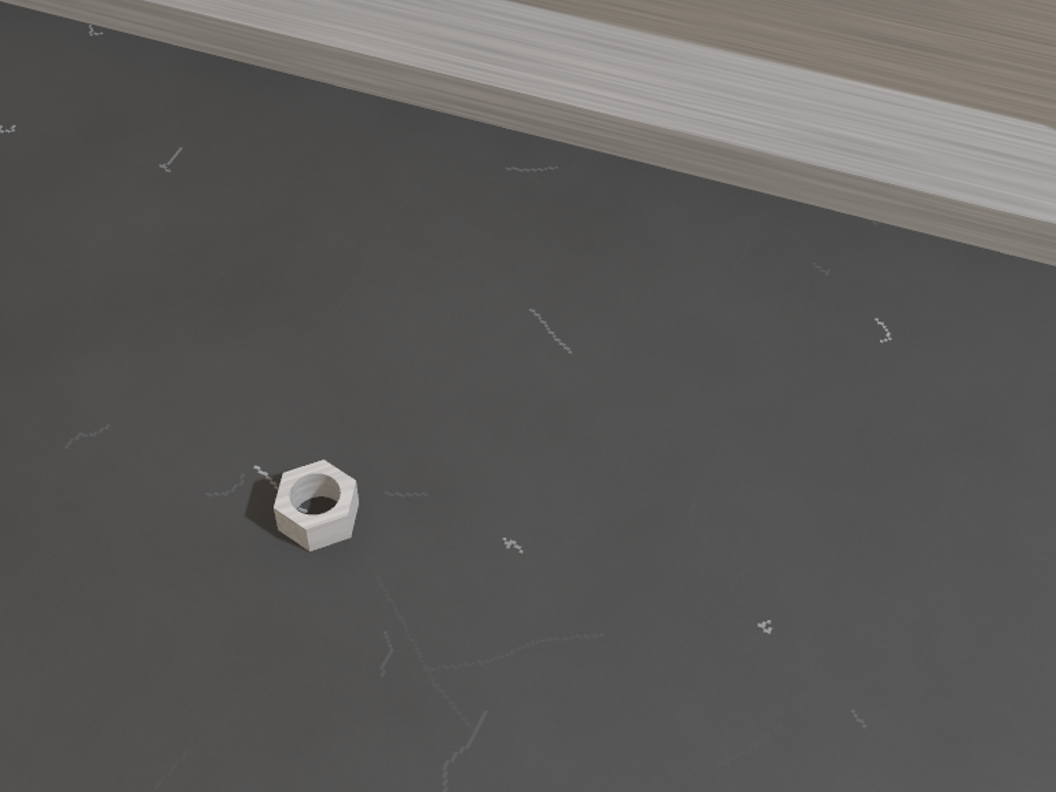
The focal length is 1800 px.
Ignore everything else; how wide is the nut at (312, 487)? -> Around 1.8 cm
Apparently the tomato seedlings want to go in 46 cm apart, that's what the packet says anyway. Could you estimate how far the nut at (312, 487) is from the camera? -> Around 39.1 cm
